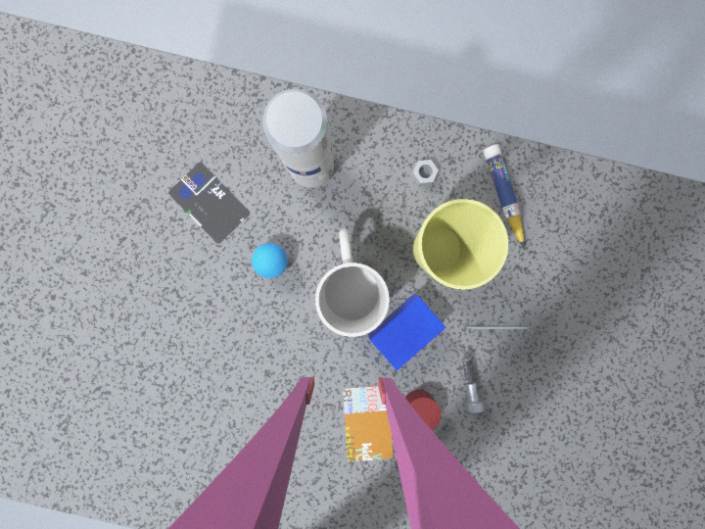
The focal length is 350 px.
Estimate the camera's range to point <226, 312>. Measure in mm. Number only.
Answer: 416
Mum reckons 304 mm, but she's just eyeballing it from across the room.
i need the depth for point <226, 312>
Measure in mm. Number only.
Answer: 416
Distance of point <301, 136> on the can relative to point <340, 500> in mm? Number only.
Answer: 405
